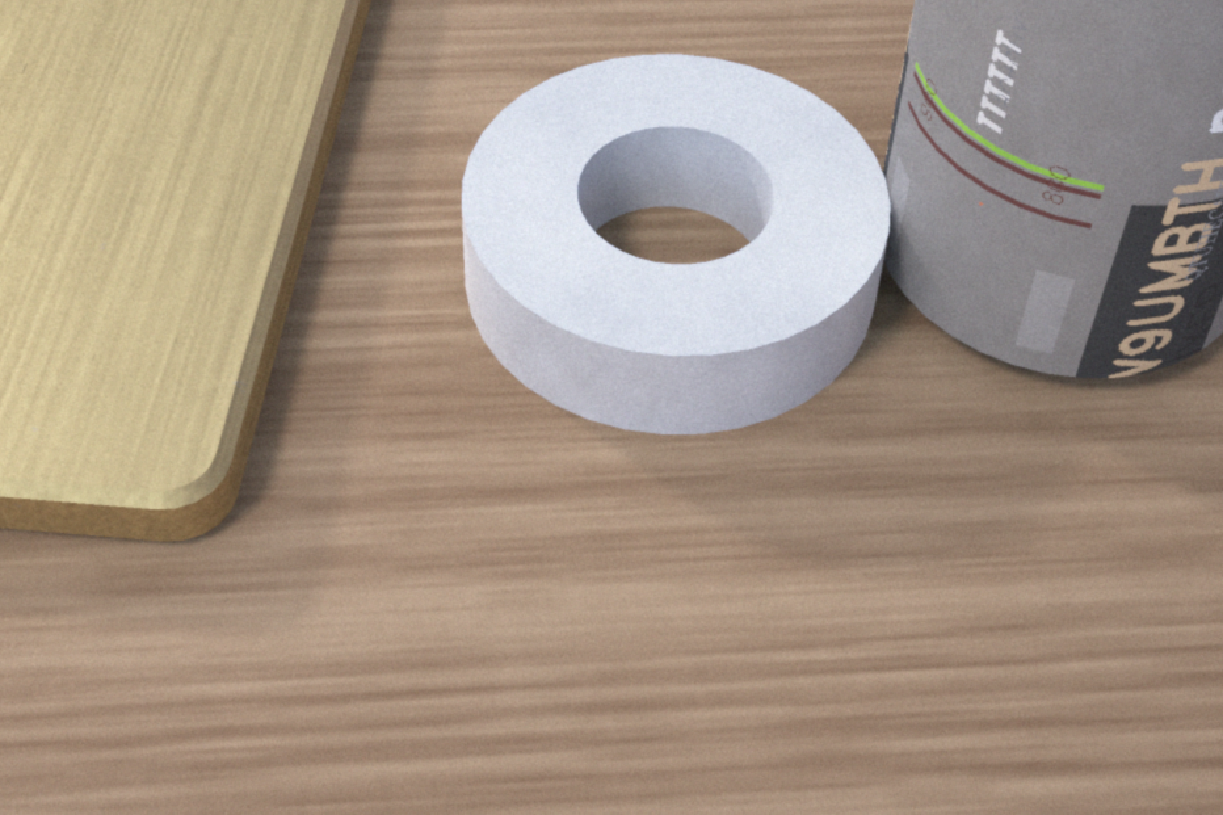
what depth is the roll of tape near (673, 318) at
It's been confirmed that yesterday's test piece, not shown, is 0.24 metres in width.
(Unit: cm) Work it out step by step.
Physical span ≈ 6.7 cm
Edges: (463, 244), (886, 244)
Span in the image = 886 - 463 = 423 px
Focal length ≈ 1810 px
Depth = focal length · physical span / span in the image = 1810 · 6.7 / 423 = 28.7 cm
